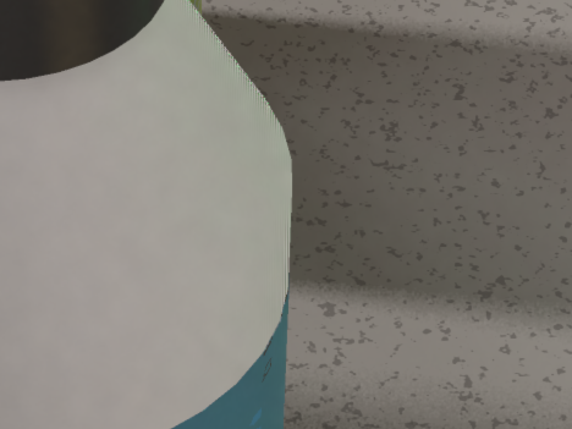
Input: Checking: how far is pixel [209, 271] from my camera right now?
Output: 24cm
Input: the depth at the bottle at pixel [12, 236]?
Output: 23cm
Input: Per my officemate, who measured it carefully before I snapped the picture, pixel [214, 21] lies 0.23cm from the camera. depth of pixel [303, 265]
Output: 36cm
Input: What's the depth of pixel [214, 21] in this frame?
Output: It looks closer to 40cm, so I'd double-check that 0.23cm.
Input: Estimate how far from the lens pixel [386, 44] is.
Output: 40cm
